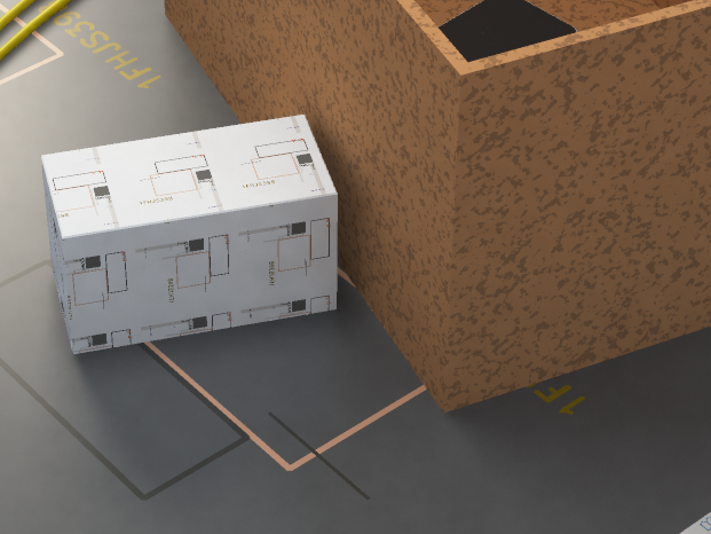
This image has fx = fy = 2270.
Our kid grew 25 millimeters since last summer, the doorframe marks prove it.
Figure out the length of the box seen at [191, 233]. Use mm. approximately 158 millimeters
